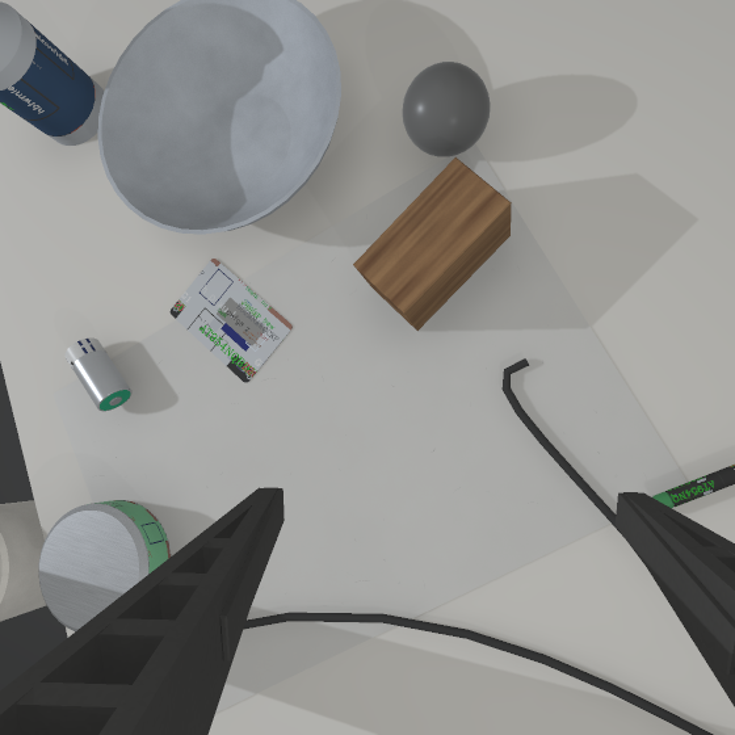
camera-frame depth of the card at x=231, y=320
Approx. 42.2 cm
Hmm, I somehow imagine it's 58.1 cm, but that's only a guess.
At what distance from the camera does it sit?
Approx. 42.2 cm
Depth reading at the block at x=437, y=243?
Approx. 33.7 cm
